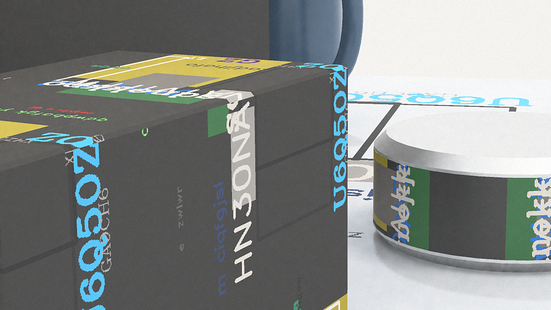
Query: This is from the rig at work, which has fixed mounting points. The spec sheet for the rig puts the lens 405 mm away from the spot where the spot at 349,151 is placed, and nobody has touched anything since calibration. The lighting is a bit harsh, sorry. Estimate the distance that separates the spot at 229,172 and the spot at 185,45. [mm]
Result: 177
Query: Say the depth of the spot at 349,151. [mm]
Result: 405
